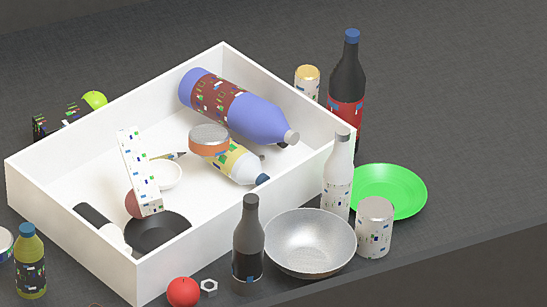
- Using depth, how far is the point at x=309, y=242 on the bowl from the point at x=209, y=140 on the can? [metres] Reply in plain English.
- The Euclidean distance from the point at x=309, y=242 on the bowl to the point at x=209, y=140 on the can measures 0.29 m.
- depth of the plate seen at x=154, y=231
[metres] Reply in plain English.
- The z-distance from the camera to the plate seen at x=154, y=231 is 3.23 m.
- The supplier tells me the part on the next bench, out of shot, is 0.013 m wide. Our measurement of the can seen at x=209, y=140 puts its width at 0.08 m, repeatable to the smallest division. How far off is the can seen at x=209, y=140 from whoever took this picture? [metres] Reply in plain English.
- The depth at the can seen at x=209, y=140 is 3.17 m.
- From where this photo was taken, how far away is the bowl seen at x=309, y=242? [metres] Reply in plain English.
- The distance from the camera to the bowl seen at x=309, y=242 is 3.12 m.
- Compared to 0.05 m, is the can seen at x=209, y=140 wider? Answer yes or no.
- Yes.
